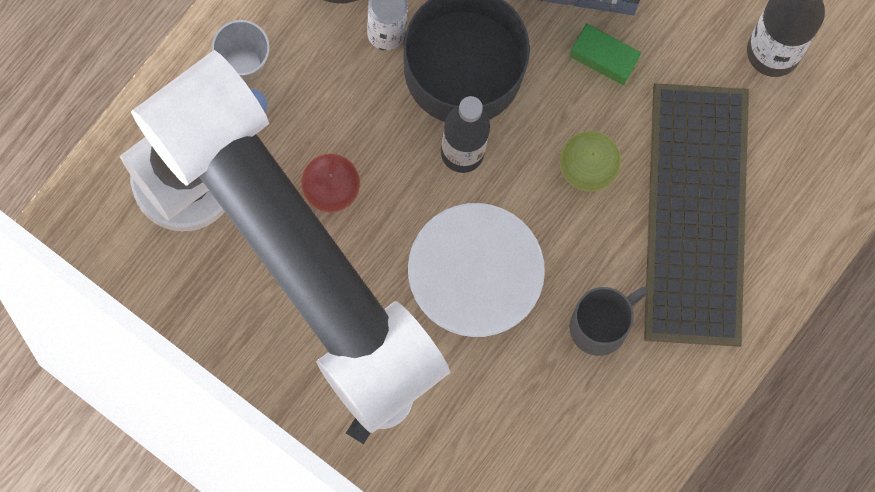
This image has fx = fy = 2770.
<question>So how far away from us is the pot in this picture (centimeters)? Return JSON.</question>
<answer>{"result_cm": 382}</answer>
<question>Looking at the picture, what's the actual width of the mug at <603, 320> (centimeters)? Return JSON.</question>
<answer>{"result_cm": 8}</answer>
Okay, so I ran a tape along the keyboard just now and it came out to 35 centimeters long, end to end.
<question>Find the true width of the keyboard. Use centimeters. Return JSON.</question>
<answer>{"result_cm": 13}</answer>
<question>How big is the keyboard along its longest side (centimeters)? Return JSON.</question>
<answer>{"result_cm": 35}</answer>
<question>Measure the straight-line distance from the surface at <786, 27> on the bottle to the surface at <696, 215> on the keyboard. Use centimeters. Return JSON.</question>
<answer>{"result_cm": 29}</answer>
